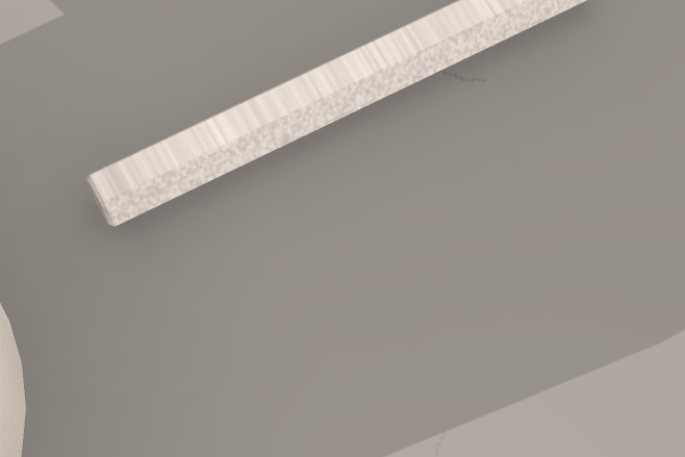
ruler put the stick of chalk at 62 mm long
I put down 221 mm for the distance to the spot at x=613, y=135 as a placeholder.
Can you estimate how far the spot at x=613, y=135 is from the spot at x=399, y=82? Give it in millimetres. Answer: 32 mm.
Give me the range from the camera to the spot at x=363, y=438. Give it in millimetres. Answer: 275 mm.
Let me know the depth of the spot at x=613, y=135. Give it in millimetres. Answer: 293 mm.
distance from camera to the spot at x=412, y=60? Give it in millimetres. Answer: 292 mm.
